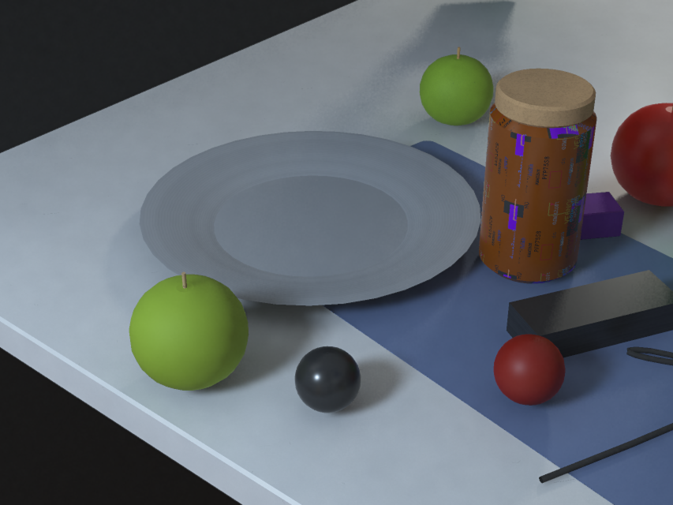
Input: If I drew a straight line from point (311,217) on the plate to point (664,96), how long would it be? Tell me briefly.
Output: Approximately 40.2 cm.
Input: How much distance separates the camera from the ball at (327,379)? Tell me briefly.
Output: Around 64 cm.
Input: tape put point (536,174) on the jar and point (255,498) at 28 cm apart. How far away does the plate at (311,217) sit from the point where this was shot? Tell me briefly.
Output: The depth is 85 cm.
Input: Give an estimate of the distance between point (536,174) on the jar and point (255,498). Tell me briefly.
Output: I get 28 cm.
